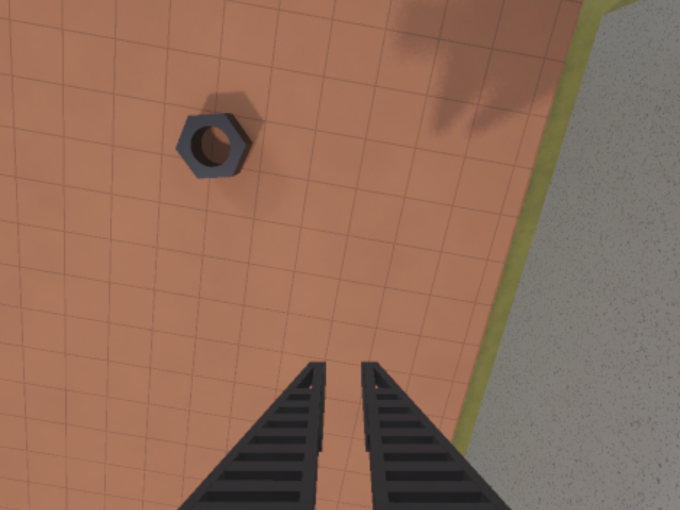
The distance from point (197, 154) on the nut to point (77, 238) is 9 cm.
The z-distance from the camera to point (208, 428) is 30 cm.
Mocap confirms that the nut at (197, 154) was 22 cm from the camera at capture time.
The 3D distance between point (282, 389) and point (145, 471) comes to 11 cm.
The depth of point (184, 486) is 29 cm.
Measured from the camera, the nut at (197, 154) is 22 cm away.
